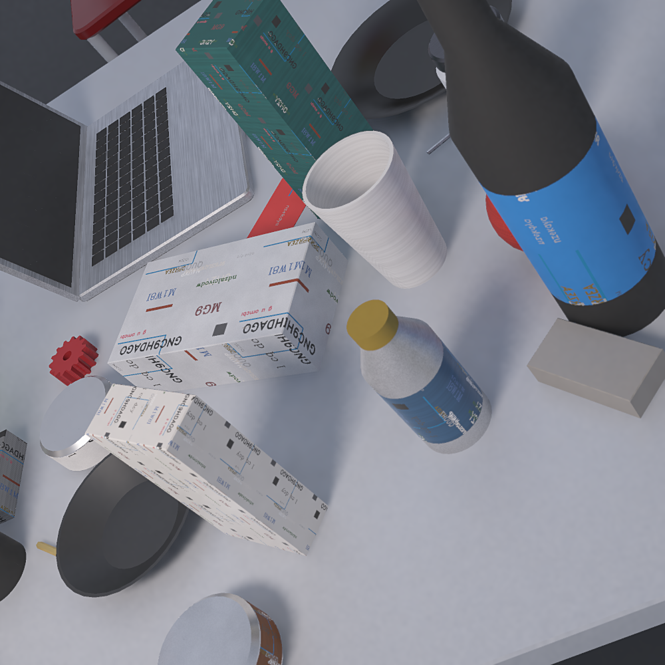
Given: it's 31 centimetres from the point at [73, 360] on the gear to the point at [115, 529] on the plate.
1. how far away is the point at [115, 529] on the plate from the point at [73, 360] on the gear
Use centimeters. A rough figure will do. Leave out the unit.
31
